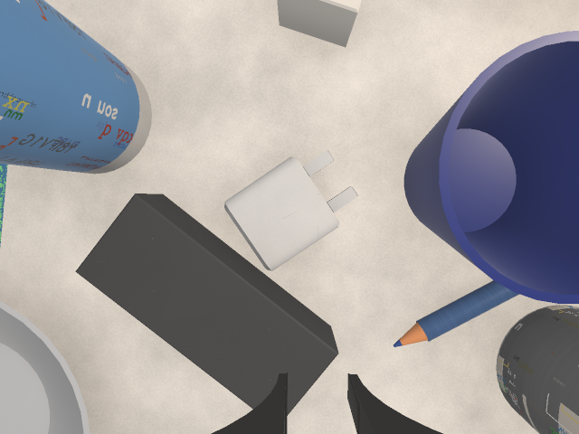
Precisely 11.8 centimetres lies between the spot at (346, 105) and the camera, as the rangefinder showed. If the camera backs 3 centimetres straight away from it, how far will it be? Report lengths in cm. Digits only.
14.8

